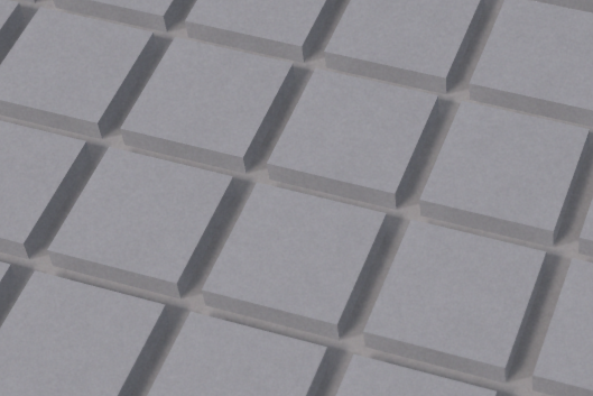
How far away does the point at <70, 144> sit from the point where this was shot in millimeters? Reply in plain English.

The point at <70, 144> has a depth from the camera of 199mm.

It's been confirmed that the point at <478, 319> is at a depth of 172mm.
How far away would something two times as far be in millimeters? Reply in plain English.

Going by the figure you gave, it's 344mm.

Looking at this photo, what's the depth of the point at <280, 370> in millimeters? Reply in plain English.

The camera sees the point at <280, 370> at a depth of 171mm.

